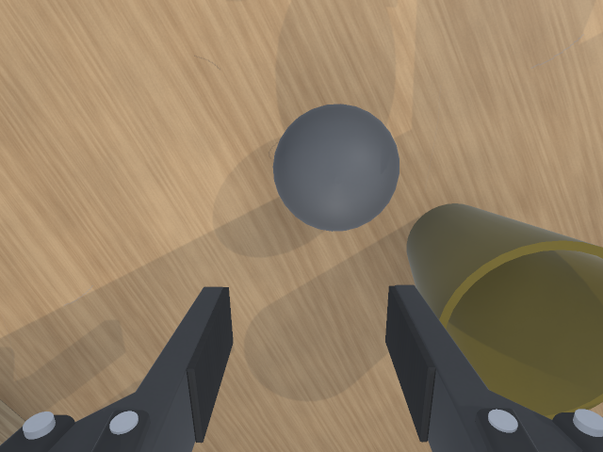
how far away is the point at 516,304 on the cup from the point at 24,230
Looks like 270 millimeters.
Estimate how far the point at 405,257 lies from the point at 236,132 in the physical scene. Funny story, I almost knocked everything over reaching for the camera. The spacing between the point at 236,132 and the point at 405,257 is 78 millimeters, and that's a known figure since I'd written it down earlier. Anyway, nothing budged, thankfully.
From what you told me, 78 millimeters.
